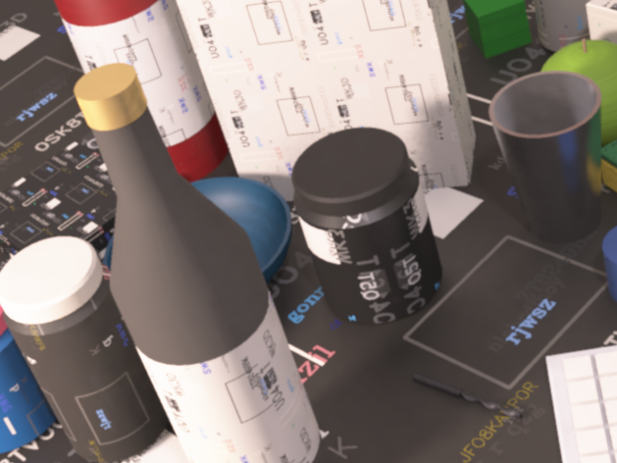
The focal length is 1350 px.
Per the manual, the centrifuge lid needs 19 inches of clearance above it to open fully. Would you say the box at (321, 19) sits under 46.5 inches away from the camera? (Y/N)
Y.
